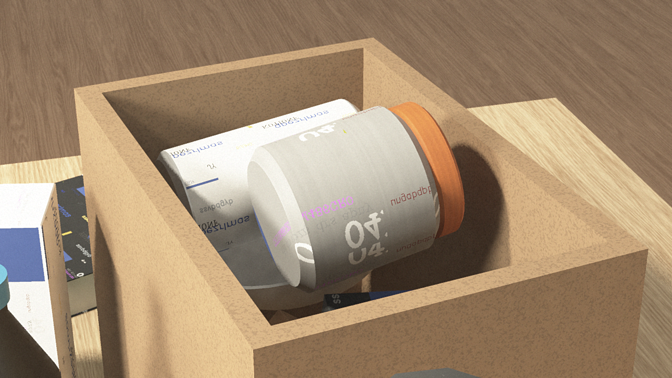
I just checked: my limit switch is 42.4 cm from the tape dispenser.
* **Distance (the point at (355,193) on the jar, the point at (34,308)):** 21.7 cm.
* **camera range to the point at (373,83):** 84.2 cm.
